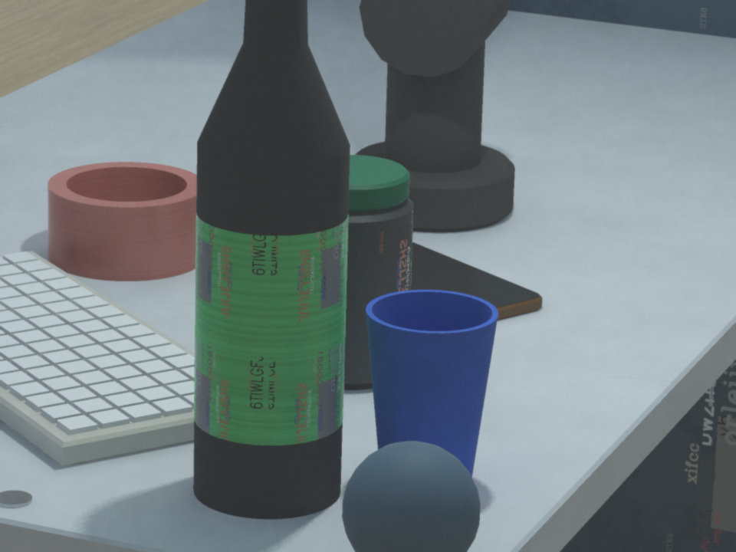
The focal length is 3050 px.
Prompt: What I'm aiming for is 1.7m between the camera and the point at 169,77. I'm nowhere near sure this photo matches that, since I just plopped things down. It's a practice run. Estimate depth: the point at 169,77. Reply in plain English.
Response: The camera sees the point at 169,77 at a depth of 2.35m.

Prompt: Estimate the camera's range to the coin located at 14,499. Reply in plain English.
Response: The camera is separated from the coin located at 14,499 by 1.55m.

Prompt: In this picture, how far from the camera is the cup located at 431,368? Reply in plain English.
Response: The cup located at 431,368 has a depth from the camera of 1.54m.

